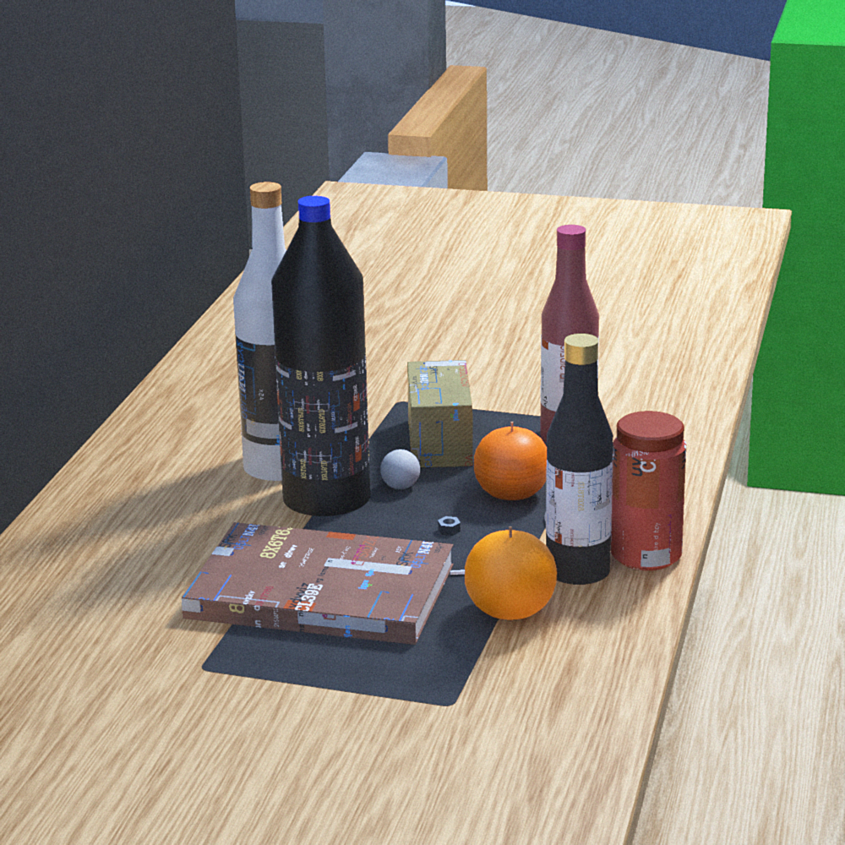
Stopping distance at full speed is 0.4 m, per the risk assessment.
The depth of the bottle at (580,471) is 1.83 m.
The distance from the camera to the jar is 1.86 m.
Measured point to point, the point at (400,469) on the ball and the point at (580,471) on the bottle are 0.26 m apart.
